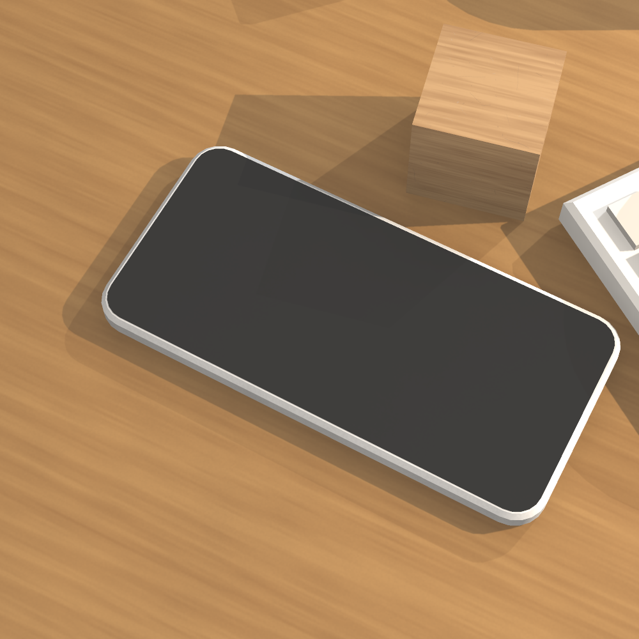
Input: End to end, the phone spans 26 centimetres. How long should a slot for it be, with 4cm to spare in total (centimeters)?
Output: 30cm
